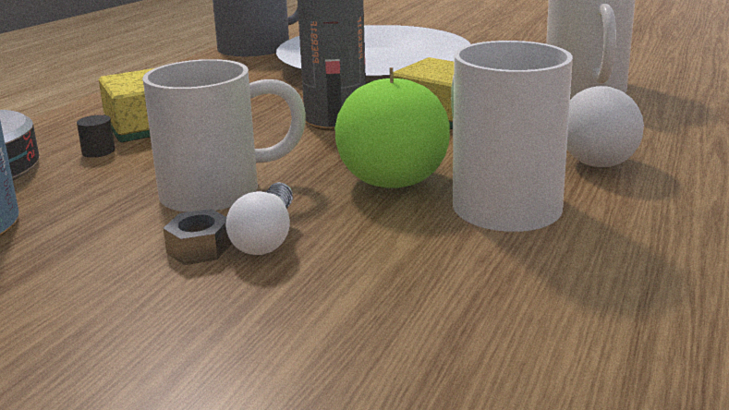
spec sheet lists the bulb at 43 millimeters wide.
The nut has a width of 42 millimeters.
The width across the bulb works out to 43 millimeters.
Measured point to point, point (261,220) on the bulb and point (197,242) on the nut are 49 millimeters apart.
